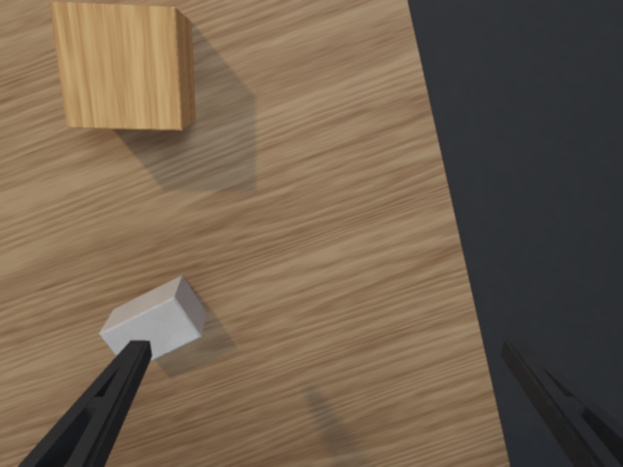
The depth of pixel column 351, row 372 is 0.222 m.
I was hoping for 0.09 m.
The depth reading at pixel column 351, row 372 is 0.222 m.
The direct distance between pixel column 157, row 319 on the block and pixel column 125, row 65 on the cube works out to 0.097 m.
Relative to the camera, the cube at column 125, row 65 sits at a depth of 0.131 m.
